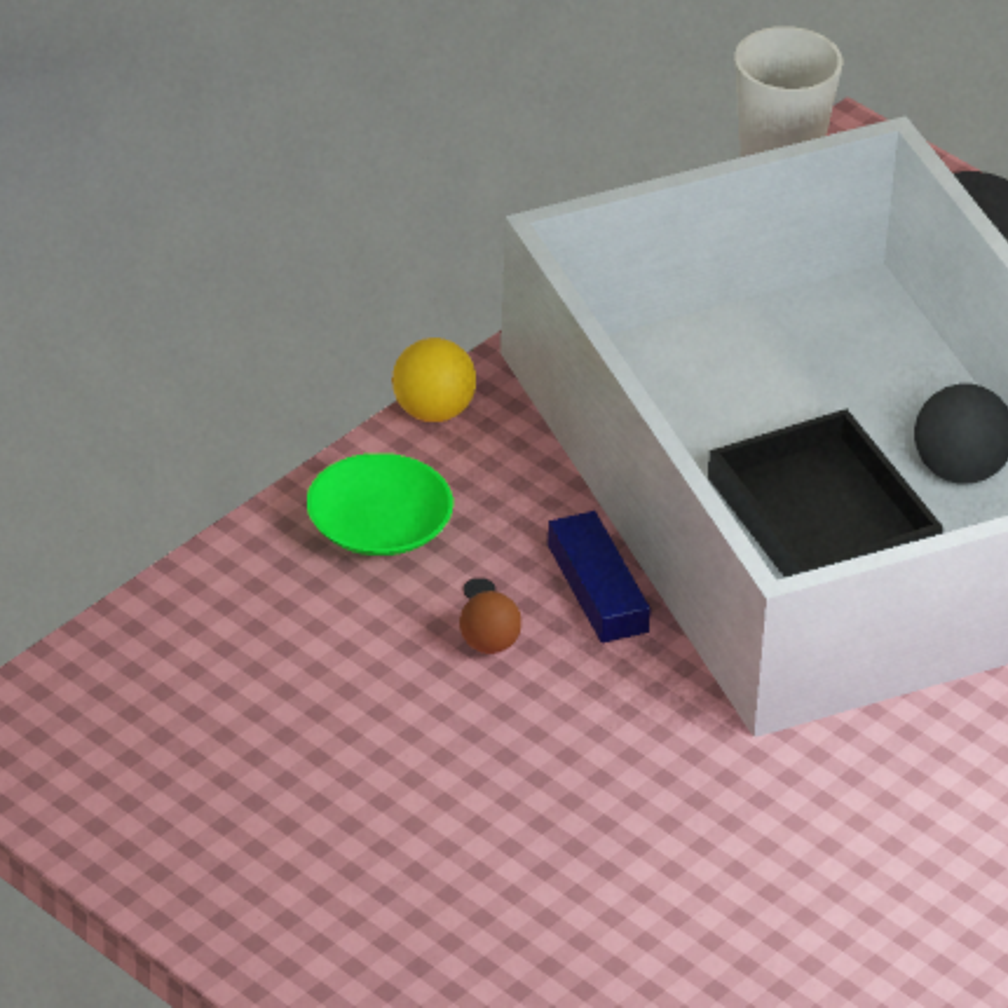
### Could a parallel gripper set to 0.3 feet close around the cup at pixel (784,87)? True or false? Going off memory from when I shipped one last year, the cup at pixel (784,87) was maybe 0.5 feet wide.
true

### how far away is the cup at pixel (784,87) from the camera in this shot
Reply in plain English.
It's 11.1 feet away.

